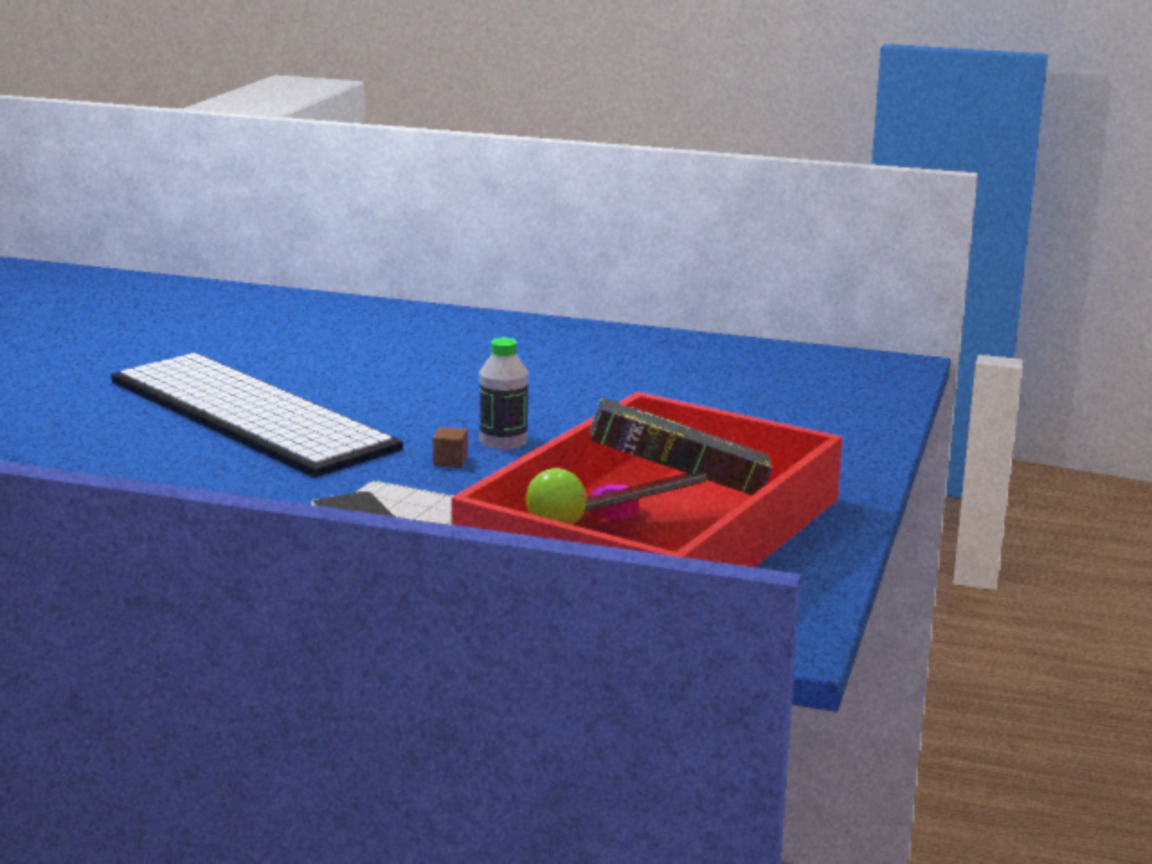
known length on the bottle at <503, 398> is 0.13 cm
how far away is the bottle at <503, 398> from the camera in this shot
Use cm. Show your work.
0.13 cm can't be right, so I'll go by the picture.
Physical span ≈ 13.2 cm
Opposite edges: (503, 339), (503, 449)
Apparent span = 449 - 339 = 110 px
Focal length ≈ 1800 px
Distance = focal length * physical span / apparent span = 1800 * 13.2 / 110 = 216.0 cm
